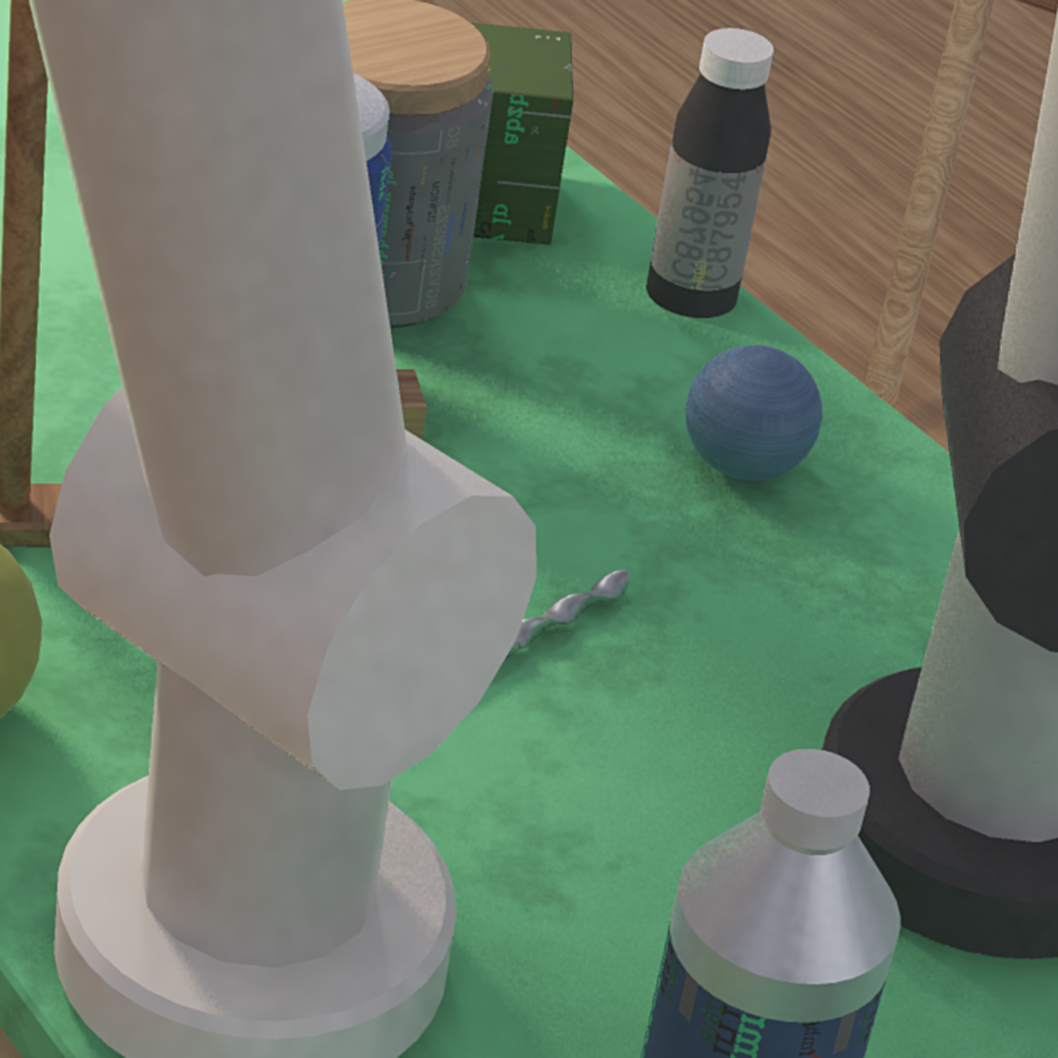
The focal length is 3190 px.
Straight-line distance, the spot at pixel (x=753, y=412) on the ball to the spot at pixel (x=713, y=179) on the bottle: 0.14 m.
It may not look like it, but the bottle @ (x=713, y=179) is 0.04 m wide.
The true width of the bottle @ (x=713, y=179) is 0.04 m.
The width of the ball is 0.05 m.
